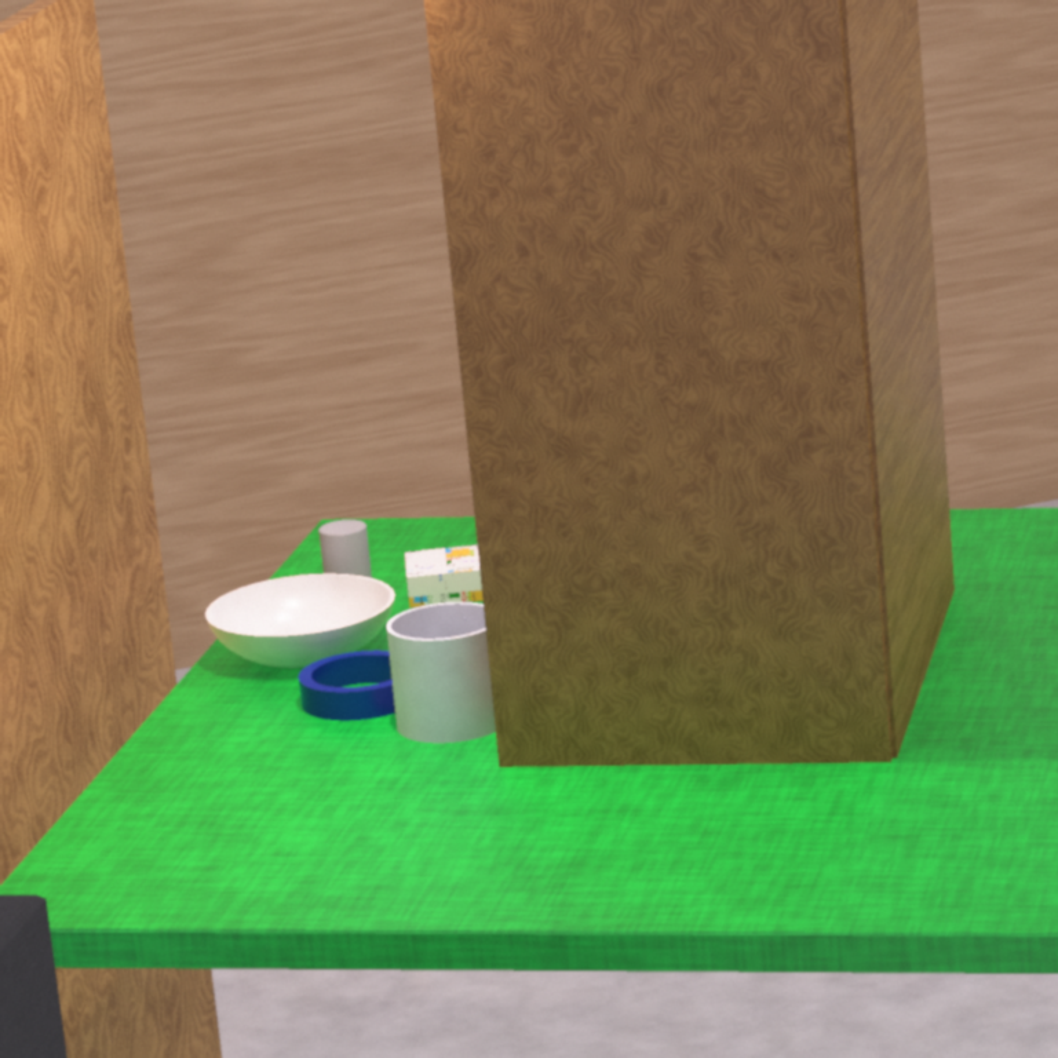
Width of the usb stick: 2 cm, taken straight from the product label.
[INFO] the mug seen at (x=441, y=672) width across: 7 cm
